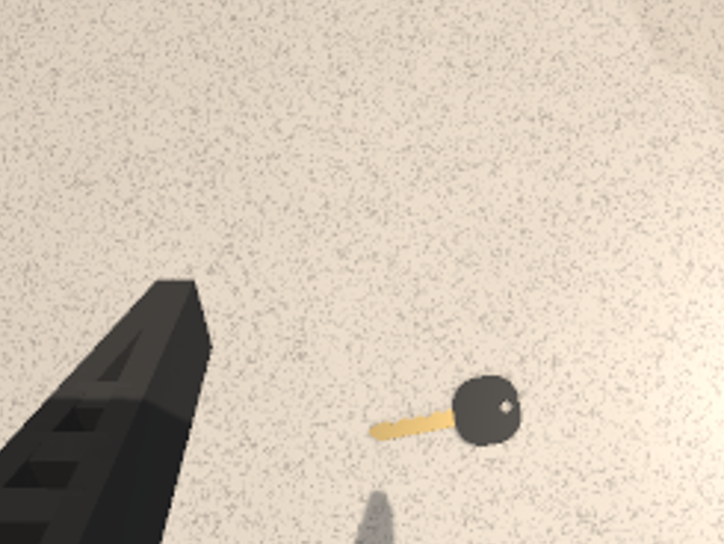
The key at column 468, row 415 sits 340mm from the camera.
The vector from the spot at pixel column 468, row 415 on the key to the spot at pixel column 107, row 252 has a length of 149mm.
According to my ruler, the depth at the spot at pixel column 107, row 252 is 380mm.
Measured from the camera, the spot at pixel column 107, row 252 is 380mm away.
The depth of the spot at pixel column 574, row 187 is 352mm.
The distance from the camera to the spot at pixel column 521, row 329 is 346mm.
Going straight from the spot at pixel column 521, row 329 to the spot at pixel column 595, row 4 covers 133mm.
